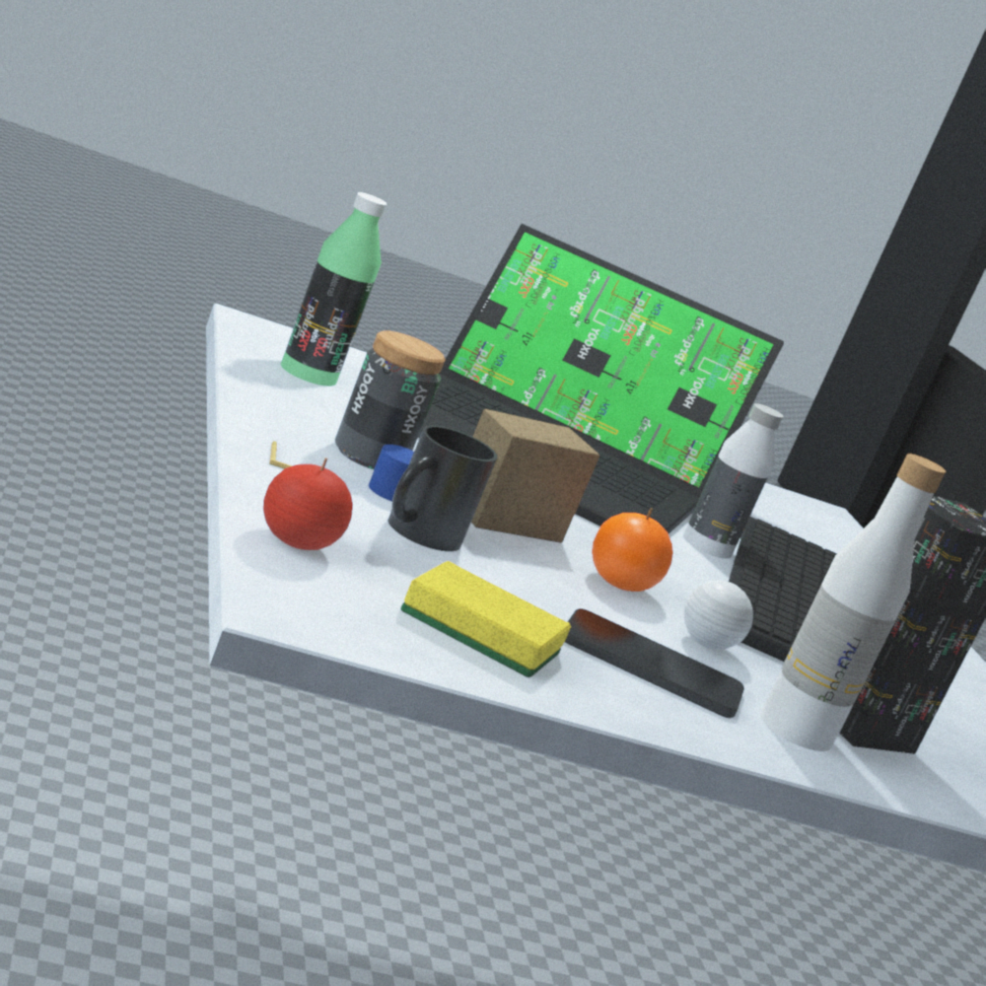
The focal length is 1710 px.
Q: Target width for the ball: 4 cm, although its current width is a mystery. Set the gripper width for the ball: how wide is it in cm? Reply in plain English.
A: That'd be about 6 cm.
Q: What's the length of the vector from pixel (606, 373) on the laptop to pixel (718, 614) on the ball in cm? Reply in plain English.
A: Around 51 cm.
